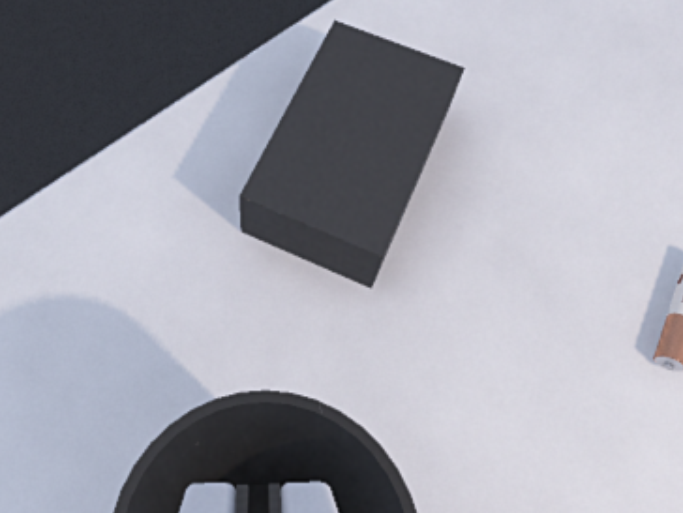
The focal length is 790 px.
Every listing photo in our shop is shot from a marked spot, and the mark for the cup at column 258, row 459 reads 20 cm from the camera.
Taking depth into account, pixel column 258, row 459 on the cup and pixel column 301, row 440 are 2 cm apart.
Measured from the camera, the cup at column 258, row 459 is 20 cm away.
